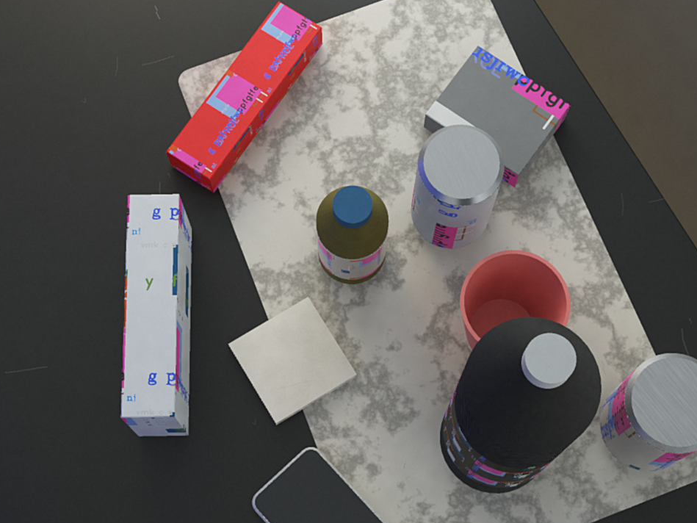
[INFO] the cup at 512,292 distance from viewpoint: 43.3 in.
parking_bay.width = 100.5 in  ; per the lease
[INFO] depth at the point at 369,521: 41.8 in.
